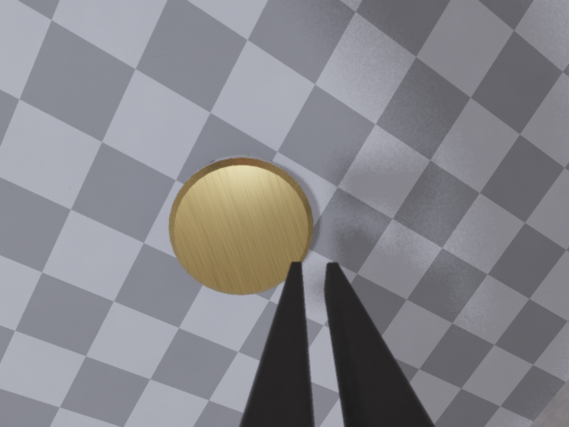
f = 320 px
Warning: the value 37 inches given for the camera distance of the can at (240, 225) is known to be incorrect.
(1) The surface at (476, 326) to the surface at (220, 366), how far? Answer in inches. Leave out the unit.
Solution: 8
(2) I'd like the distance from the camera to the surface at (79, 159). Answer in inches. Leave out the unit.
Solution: 8
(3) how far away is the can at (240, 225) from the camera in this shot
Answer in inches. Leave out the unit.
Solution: 7
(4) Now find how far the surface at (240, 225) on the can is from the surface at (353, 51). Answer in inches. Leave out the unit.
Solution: 5
